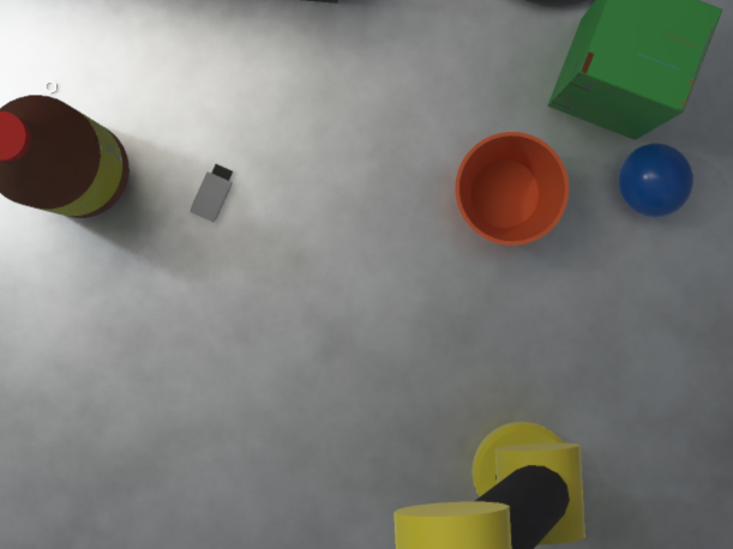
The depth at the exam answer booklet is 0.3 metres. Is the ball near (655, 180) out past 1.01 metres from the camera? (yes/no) yes
